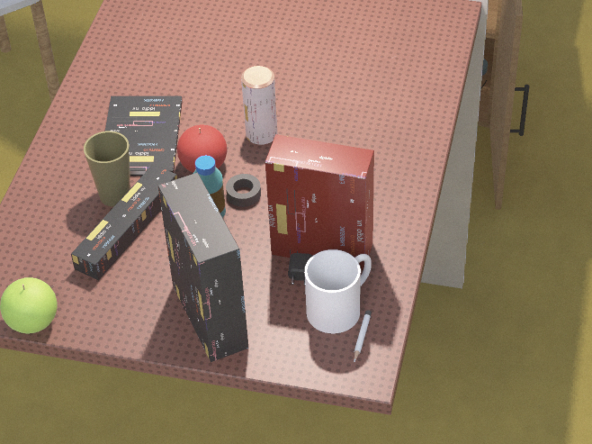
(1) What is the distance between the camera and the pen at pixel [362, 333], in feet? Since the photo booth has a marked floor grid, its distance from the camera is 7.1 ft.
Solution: 7.1
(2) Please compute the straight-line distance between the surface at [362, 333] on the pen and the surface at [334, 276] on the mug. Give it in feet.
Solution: 0.3
